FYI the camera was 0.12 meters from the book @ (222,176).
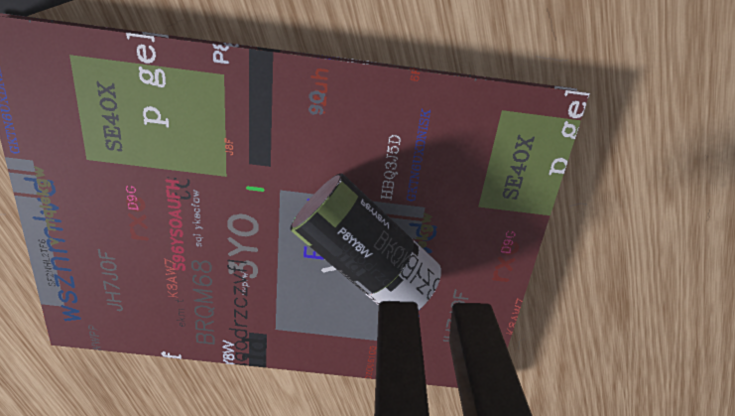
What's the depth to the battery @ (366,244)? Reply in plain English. 0.105 meters from the camera.
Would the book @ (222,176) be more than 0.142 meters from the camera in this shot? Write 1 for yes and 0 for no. 0
